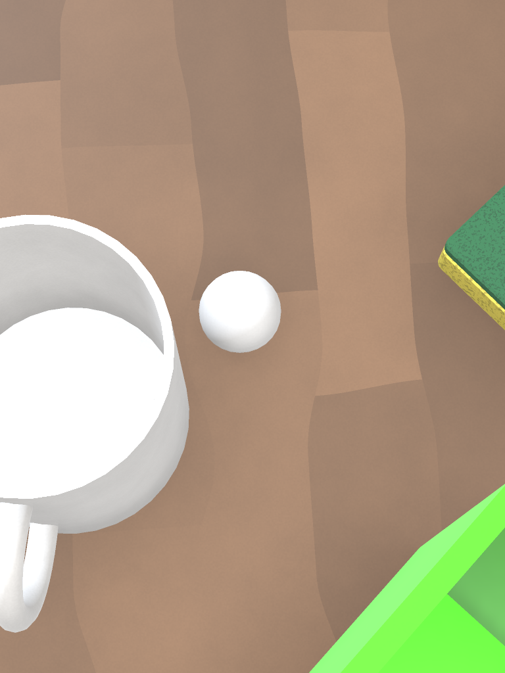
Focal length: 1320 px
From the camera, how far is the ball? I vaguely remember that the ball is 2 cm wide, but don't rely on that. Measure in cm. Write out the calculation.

Actual size ≈ 2.9 cm
Edges: (211, 340), (268, 282)
Size in the image = √((268 − 211)² + (340 − 282)²) = 81 px
Distance from the camera = focal length × actual size ÷ size in the image = 1320 × 2.9 ÷ 81 = 47.3 cm
